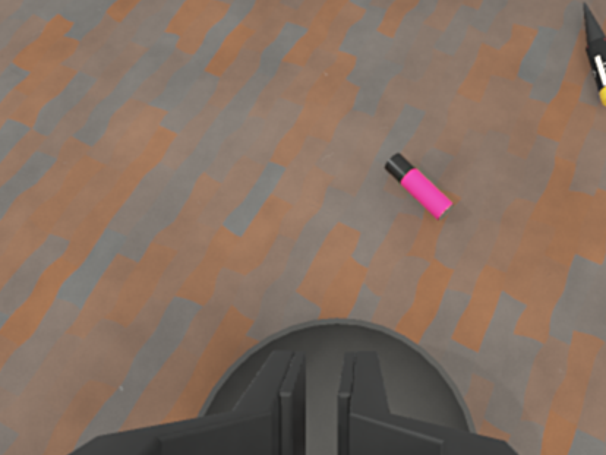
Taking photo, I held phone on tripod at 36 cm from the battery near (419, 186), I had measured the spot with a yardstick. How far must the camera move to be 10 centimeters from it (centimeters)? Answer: 26 centimeters.
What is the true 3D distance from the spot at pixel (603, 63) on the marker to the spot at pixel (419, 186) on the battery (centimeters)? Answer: 16.7 centimeters.
